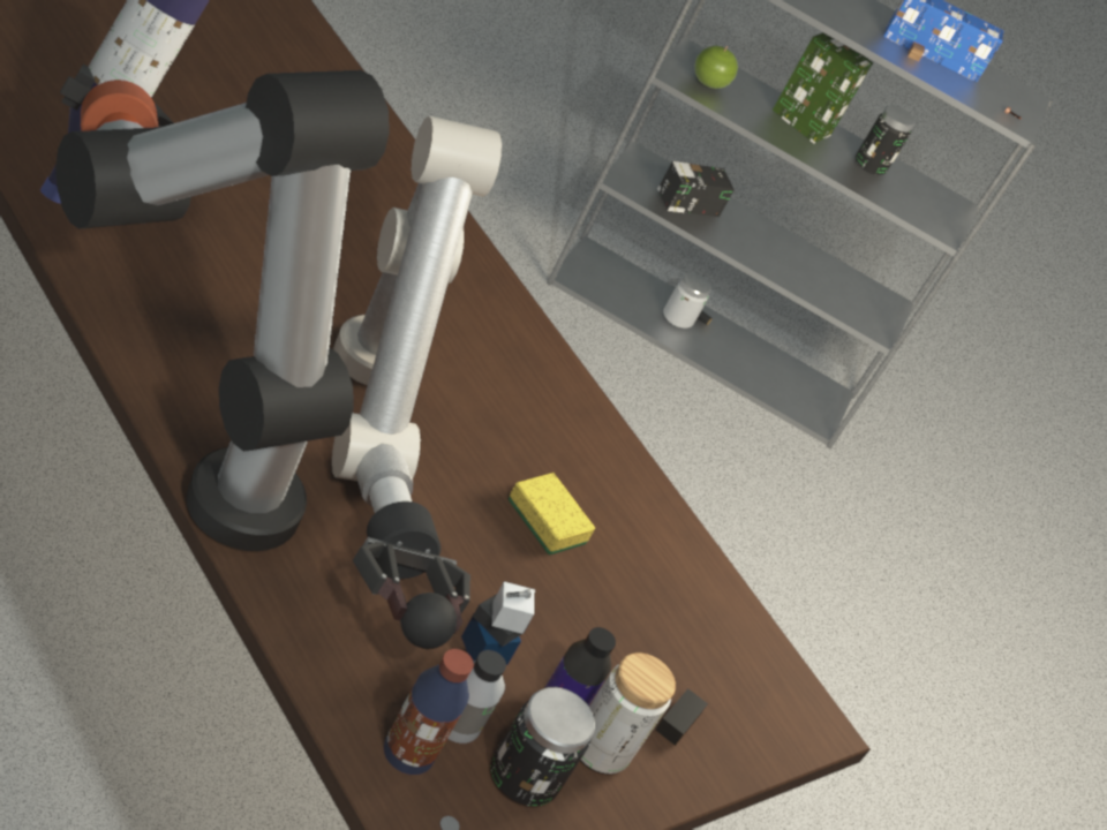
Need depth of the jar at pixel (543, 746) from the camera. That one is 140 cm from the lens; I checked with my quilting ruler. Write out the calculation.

Depth = 140.0 cm (from the question)
There's nothing to calculate: the depth is 140.0 cm.
